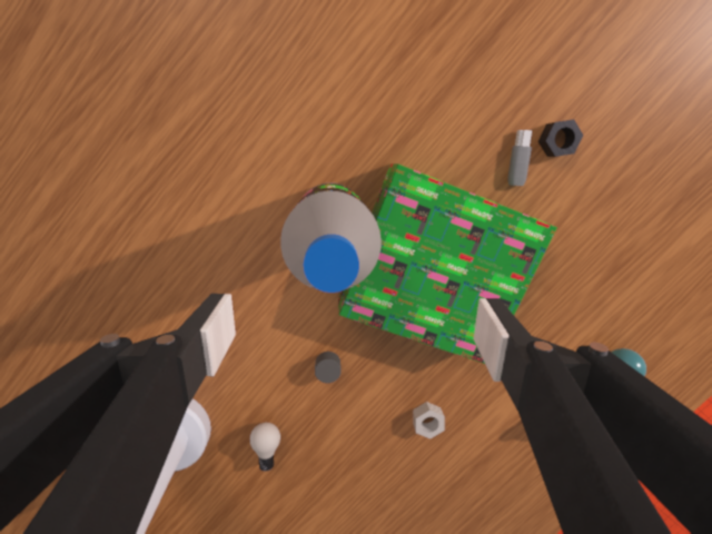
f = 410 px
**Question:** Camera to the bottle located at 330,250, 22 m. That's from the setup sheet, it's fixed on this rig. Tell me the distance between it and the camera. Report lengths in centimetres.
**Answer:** About 21.8 centimetres, going by the photo. Is 22 m a typo?

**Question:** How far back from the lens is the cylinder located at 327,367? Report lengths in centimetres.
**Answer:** About 43.6 centimetres.

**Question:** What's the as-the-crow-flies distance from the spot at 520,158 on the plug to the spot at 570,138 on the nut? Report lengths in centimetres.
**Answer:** About 5.4 centimetres.

